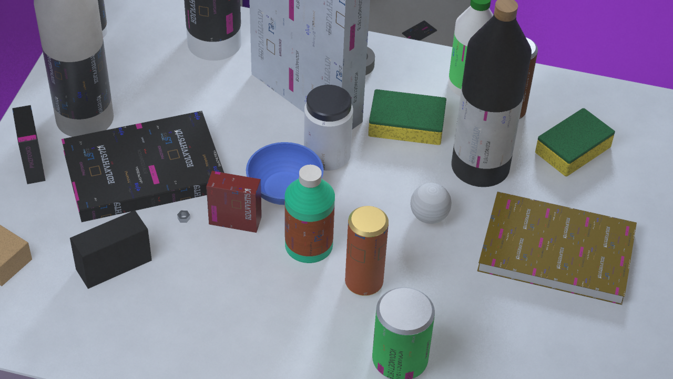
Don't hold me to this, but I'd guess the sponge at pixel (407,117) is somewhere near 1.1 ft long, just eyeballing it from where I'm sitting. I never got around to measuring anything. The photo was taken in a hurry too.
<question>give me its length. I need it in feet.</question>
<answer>0.4</answer>
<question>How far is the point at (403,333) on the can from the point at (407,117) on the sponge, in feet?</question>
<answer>1.5</answer>
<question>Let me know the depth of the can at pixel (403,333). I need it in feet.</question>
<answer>5.3</answer>
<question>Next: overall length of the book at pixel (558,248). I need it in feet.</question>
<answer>0.7</answer>
